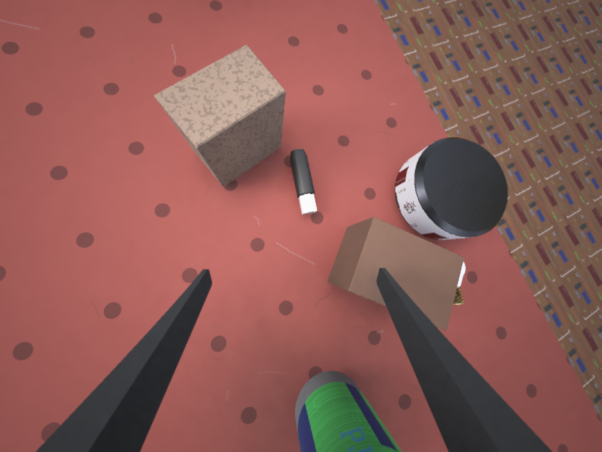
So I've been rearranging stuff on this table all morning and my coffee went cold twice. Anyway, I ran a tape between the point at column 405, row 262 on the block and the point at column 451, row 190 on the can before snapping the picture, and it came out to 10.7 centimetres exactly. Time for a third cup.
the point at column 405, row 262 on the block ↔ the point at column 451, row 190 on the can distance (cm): 10.7
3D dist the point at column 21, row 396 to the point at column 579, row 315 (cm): 289.7
